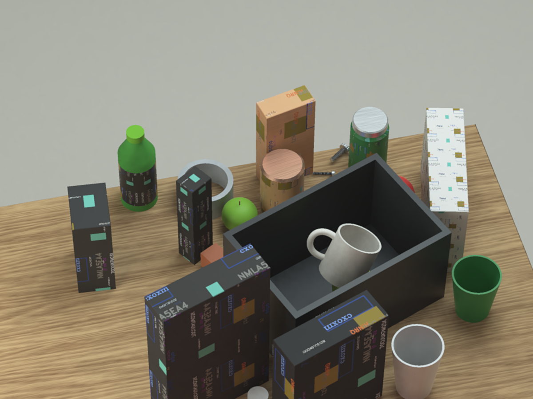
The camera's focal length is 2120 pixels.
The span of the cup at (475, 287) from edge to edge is 7 cm.
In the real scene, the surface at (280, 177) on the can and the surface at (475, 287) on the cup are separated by 37 cm, point to point.
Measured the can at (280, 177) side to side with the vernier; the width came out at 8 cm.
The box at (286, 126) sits 386 cm from the camera.
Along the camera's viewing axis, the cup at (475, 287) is 380 cm out.
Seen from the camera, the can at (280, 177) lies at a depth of 384 cm.
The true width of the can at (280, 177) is 8 cm.
